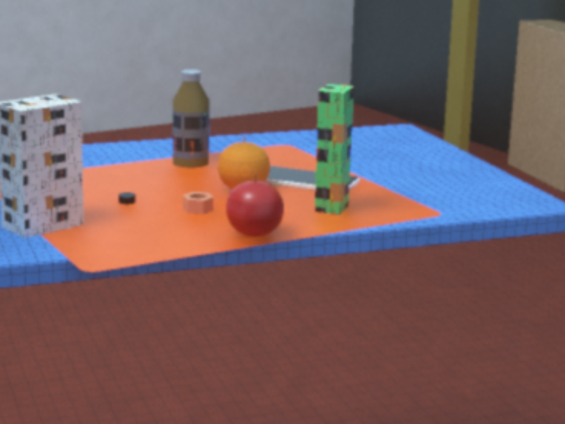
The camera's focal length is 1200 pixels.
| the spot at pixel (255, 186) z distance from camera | 1.56 m |
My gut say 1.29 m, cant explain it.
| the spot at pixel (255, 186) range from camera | 1.56 m |
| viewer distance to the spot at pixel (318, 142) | 1.67 m |
